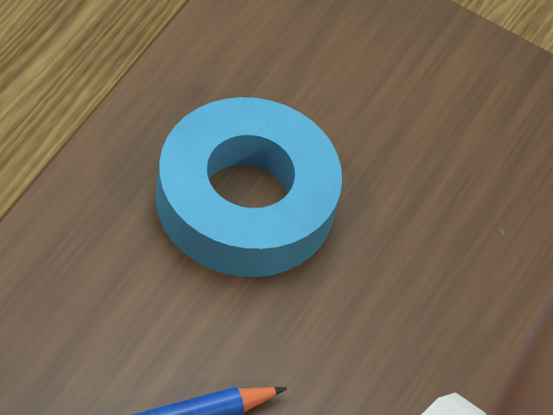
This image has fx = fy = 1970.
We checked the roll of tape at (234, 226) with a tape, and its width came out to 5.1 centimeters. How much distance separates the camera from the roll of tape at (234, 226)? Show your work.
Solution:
Actual size ~ 5.1 cm (given)
Edges: (158, 170), (336, 203)
Size in the image = sqrt((336 - 158)**2 + (203 - 170)**2) = 181 px
Distance from the camera = focal length * actual size / size in the image = 1970 * 5.1 / 181 = 55.5 cm
